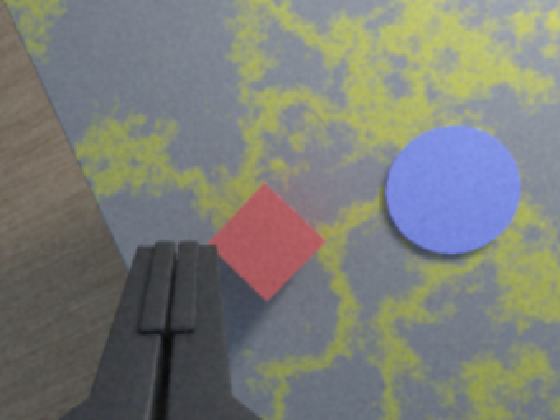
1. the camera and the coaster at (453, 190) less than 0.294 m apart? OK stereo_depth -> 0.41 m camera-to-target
no
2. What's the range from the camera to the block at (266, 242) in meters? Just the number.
0.357
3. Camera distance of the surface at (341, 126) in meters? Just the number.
0.418
